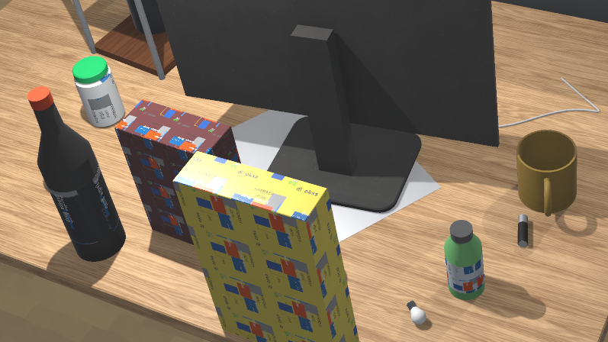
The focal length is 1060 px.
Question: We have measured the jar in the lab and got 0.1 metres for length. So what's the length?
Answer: 0.1 metres.

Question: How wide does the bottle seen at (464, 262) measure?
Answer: 0.04 metres.

